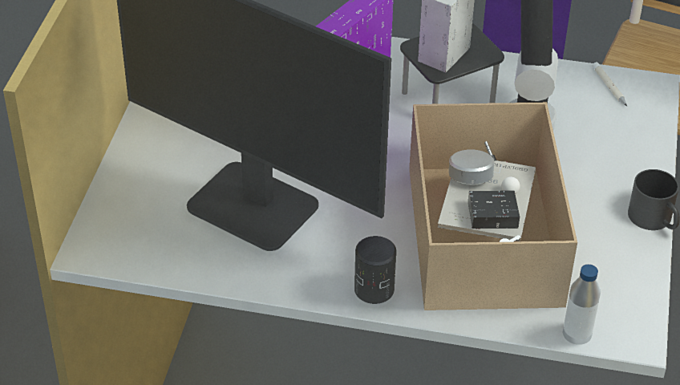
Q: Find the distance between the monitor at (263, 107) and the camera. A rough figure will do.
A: 2.6m
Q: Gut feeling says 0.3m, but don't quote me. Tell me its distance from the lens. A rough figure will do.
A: 2.6m
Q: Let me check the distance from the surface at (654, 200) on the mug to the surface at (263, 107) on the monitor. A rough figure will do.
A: 0.8m
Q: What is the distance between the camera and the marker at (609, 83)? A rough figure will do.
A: 3.1m
